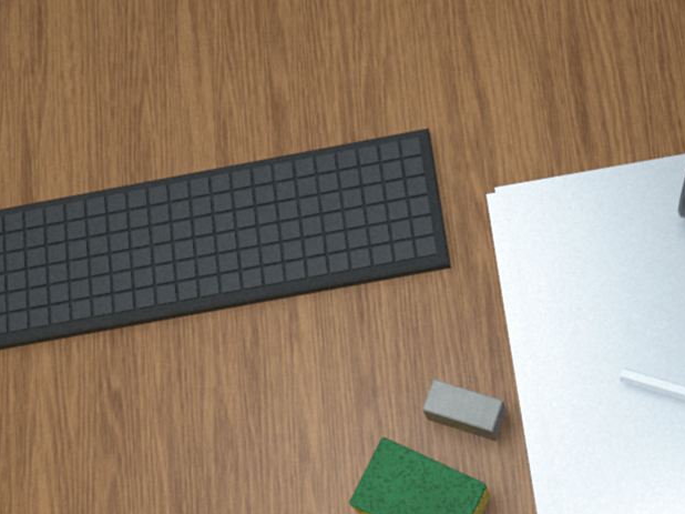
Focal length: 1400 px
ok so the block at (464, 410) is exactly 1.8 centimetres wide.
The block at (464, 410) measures 1.8 centimetres across.
